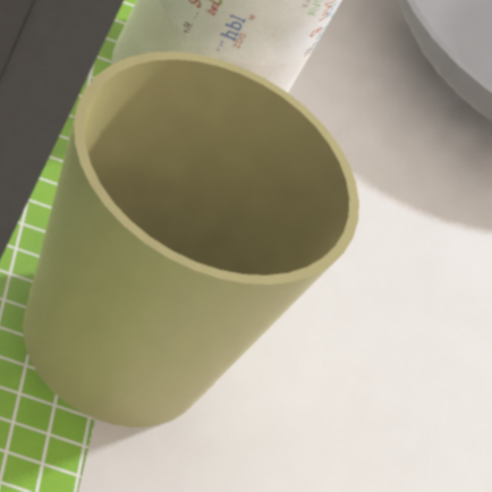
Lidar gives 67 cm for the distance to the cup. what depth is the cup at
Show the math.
Depth = 67.0 cm (from the question)
There's nothing to calculate: the depth is 67.0 cm.
